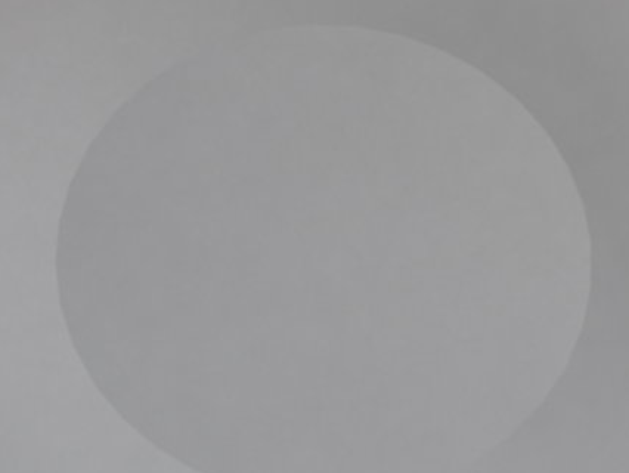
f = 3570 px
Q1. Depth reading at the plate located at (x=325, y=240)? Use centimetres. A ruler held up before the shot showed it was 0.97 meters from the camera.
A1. From what you told me, 97 centimetres.

